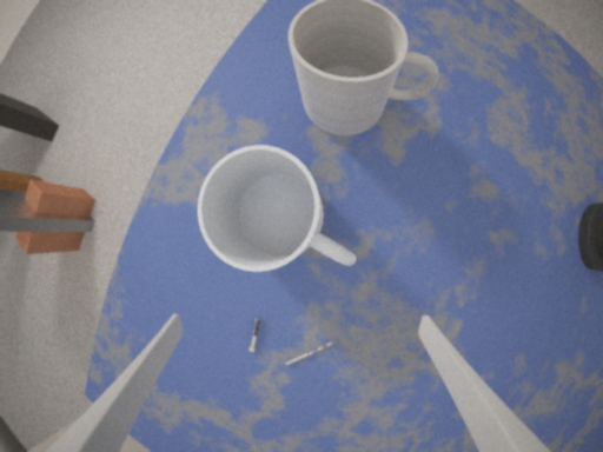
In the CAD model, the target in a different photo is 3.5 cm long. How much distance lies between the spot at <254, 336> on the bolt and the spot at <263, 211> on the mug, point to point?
~12.5 cm

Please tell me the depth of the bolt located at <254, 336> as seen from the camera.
~26.2 cm

